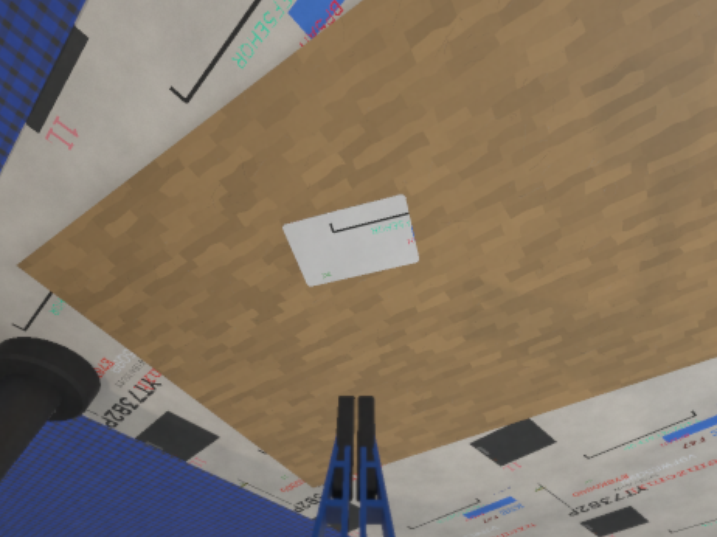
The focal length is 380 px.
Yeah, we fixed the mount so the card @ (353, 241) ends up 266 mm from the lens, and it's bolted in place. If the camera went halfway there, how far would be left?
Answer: 133 mm
